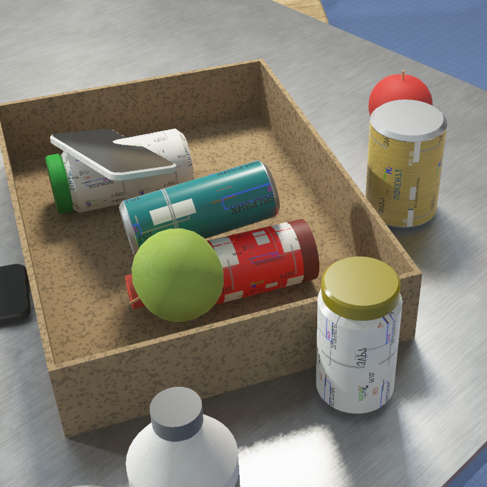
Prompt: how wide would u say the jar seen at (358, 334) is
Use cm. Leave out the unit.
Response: 6.1

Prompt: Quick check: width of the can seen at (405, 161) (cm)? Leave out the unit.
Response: 7.2

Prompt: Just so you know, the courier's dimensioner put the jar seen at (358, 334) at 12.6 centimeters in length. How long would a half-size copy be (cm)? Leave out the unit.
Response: 6.3

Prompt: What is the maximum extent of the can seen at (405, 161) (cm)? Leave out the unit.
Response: 12.6

